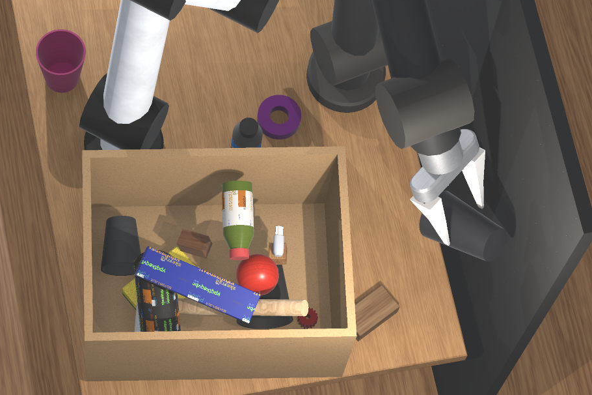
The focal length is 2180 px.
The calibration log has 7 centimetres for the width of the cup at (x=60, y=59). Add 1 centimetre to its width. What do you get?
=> 8 centimetres.
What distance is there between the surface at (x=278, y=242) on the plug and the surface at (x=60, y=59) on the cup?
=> 47 centimetres.
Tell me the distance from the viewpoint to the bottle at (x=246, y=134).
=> 323 centimetres.
